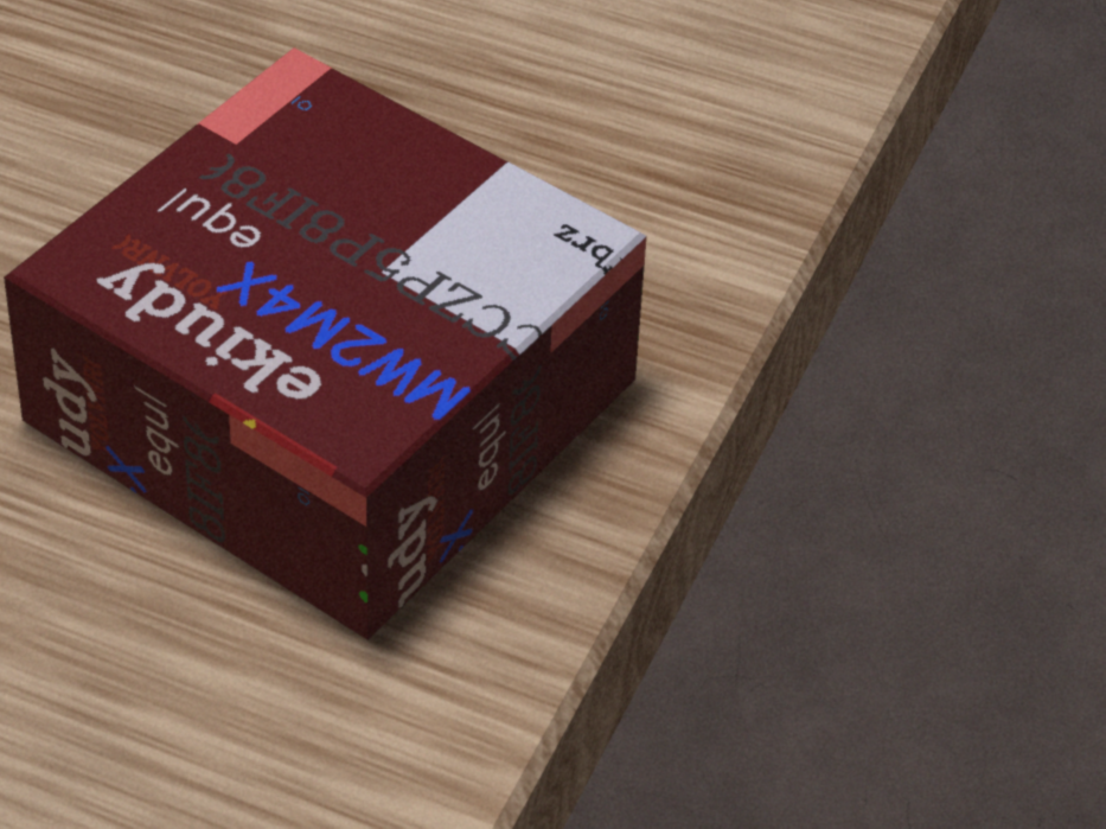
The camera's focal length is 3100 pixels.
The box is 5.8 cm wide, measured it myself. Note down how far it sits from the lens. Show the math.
True size = 5.8 cm, as given
Edge pixels: (115, 189), (548, 464)
Size in pixels = √((548 - 115)² + (464 - 189)²) = 513 px
Depth = focal length · true size / size in pixels = 3100 · 5.8 / 513 = 35.0 cm
